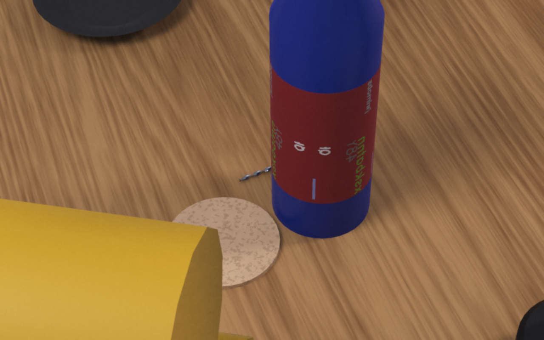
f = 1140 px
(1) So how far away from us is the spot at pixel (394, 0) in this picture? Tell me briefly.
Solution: Somewhere near 41.4 in.
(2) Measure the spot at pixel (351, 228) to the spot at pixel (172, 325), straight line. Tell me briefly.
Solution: Looks like 18.6 in.
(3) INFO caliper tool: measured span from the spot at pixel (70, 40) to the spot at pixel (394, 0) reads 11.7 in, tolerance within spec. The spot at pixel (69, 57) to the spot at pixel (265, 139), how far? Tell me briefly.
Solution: It comes to 7.9 in.
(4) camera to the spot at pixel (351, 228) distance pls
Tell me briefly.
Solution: The camera is 33.9 in from the spot at pixel (351, 228).
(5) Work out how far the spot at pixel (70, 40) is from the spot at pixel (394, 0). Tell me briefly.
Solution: Straight line: 11.7 in.
